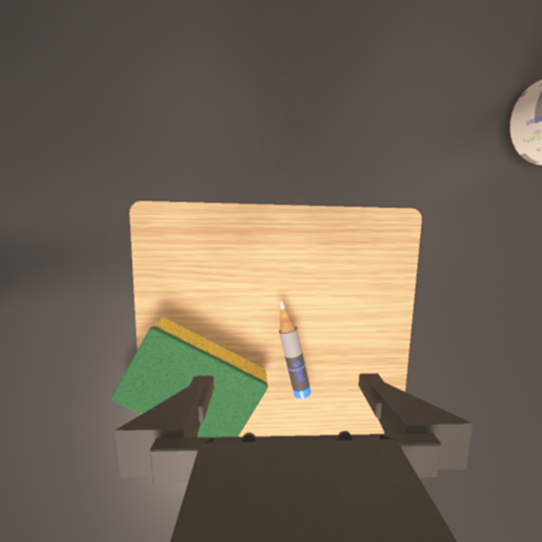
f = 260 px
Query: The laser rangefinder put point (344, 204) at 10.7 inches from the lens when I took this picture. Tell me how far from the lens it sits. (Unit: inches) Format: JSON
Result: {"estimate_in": 10.7}
